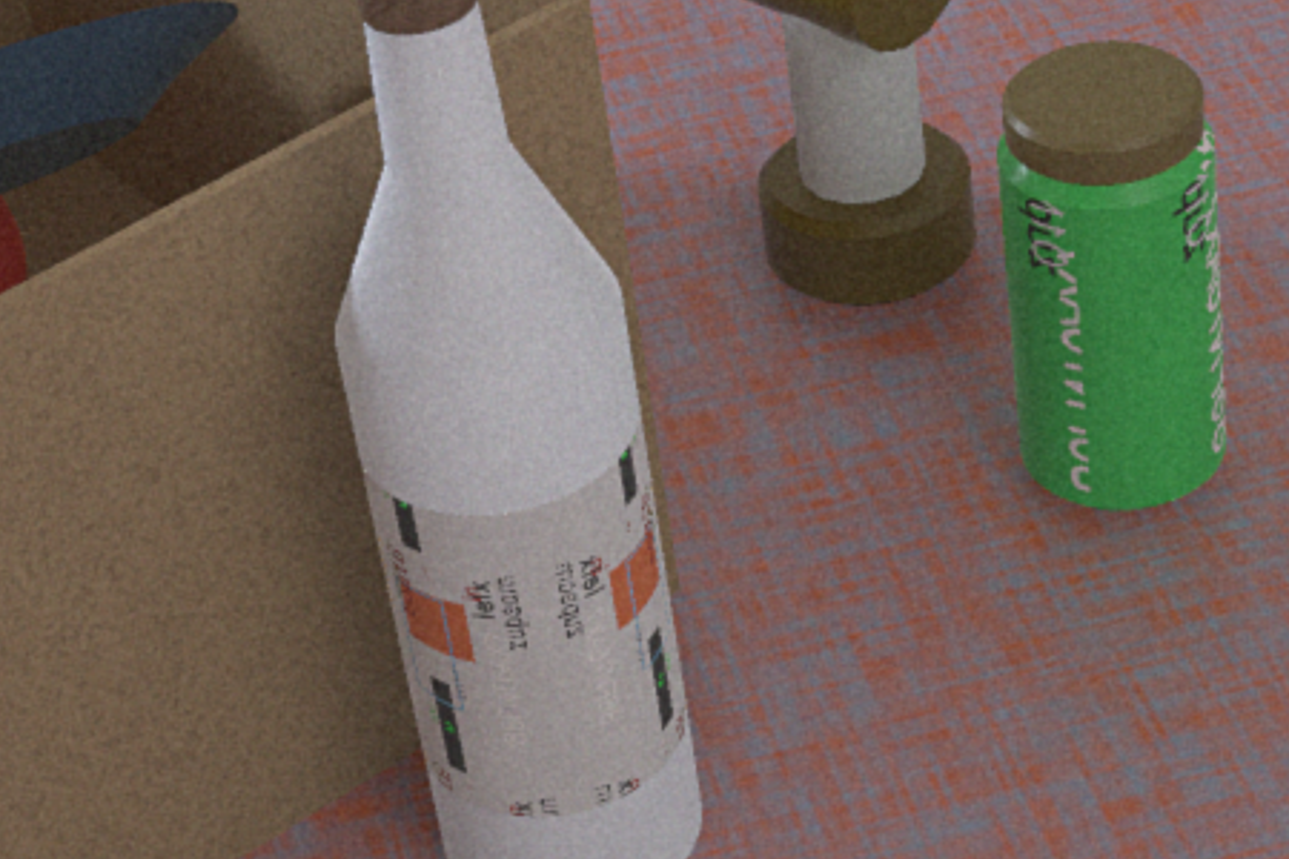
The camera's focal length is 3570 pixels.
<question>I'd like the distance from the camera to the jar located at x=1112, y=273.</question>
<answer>About 41 inches from the camera.</answer>
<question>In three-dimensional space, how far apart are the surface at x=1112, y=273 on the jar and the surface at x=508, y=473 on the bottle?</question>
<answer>My estimate is 9.1 inches.</answer>
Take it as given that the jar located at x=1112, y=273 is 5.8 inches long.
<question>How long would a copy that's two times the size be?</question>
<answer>That comes to 11.6 inches.</answer>
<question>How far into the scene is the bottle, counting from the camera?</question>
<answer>That's 36.4 inches.</answer>
